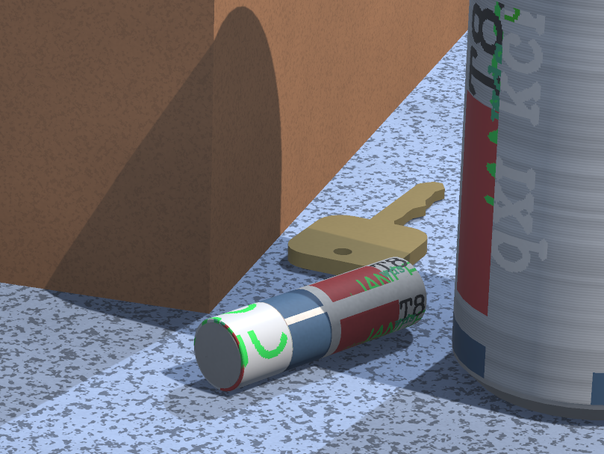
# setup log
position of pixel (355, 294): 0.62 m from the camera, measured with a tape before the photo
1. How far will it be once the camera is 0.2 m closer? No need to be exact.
It works out to 0.42 m.
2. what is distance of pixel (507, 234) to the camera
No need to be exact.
That's 0.59 m.
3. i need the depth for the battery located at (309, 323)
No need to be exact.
0.61 m.
